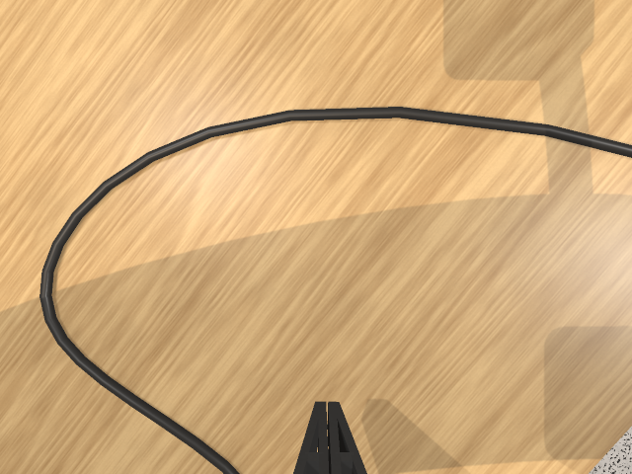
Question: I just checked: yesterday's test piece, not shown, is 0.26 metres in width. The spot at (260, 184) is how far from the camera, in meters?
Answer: 0.157

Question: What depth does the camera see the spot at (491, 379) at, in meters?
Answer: 0.15

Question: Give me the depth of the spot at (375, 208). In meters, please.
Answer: 0.153

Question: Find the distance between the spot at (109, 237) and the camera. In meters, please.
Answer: 0.162

